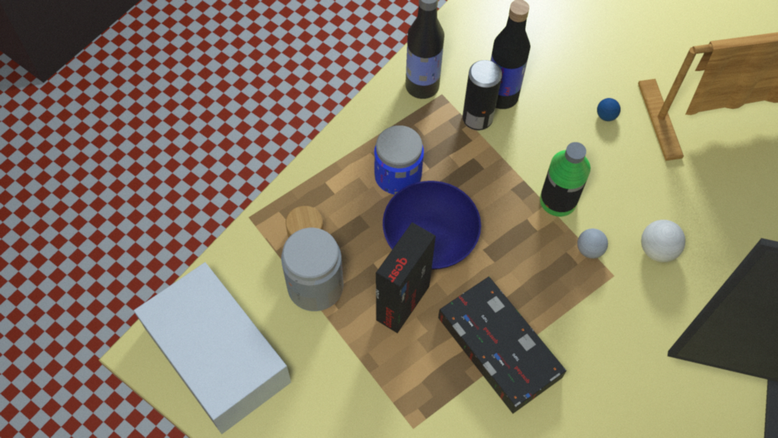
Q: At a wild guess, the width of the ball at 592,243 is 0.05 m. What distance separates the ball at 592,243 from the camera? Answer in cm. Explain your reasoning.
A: Real span ≈ 4.6 cm
Endpoints: (577, 243), (607, 243)
Span in the image = 607 − 577 = 30 px
Focal length ≈ 930 px
Depth = focal length × real span ÷ span in the image = 930 × 4.6 ÷ 30 = 142.6 cm
